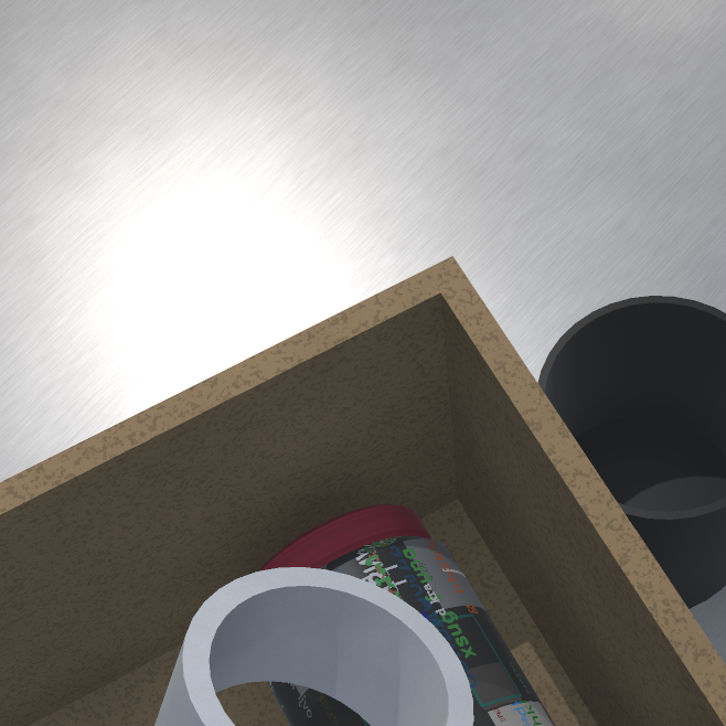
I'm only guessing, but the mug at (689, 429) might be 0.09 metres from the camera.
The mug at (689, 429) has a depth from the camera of 0.7 metres.
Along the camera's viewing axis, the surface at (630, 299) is 0.62 metres out.
